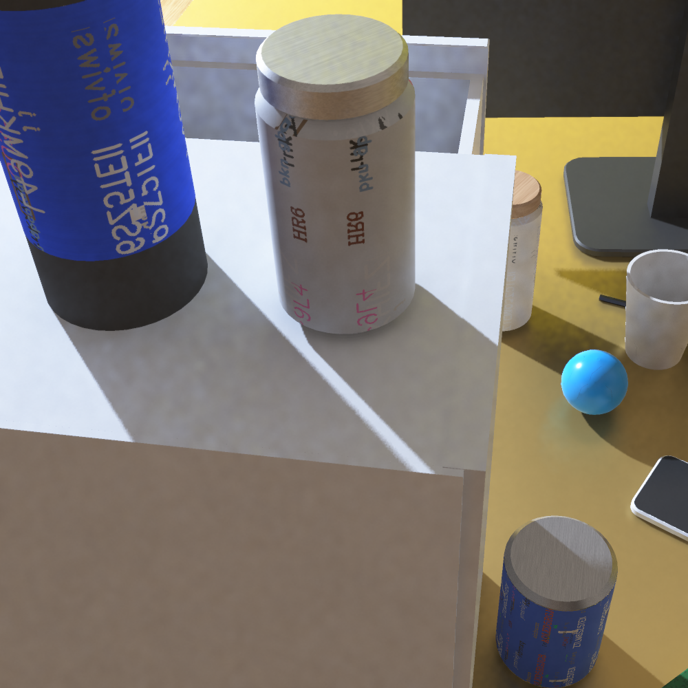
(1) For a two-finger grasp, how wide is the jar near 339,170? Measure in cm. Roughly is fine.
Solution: 6 centimeters
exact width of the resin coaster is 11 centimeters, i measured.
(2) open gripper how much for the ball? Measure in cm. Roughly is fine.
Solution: 6 centimeters
